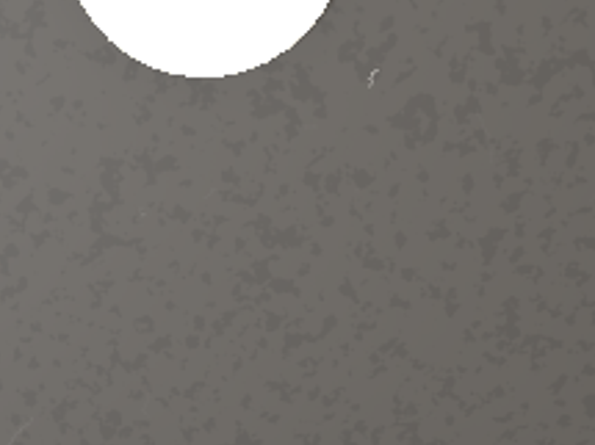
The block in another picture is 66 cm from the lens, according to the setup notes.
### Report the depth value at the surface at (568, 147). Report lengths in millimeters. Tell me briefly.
The z-distance from the camera to the surface at (568, 147) is 353 mm.

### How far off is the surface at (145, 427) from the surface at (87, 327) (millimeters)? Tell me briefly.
The distance from the surface at (87, 327) to the surface at (145, 427) is 45 mm.

